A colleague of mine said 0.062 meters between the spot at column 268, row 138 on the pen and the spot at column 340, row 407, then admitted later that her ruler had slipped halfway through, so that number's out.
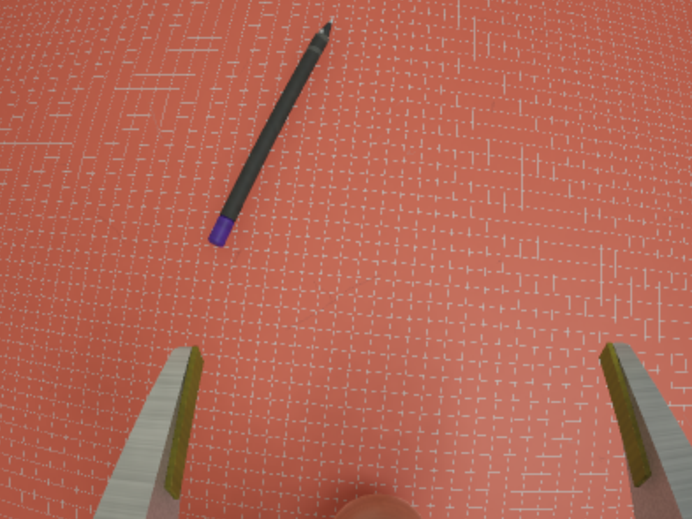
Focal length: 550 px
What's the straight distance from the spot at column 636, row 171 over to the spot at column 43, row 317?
0.3 meters
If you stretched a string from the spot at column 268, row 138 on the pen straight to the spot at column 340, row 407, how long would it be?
0.124 meters
